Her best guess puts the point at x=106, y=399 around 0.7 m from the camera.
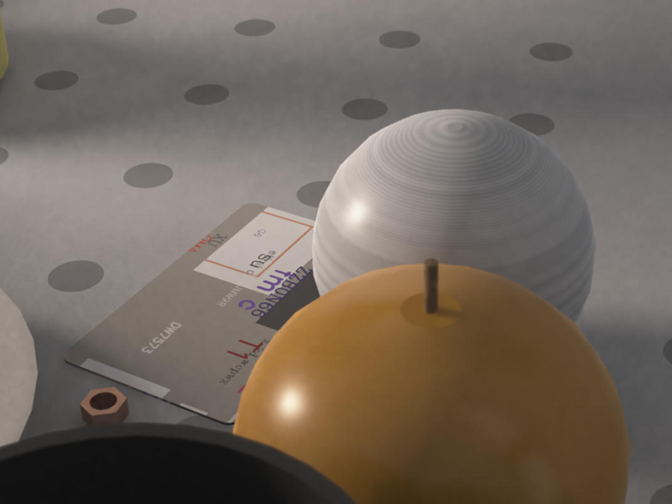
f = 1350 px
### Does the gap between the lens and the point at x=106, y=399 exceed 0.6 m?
no

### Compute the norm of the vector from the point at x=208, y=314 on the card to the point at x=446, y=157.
Roughly 0.09 m.

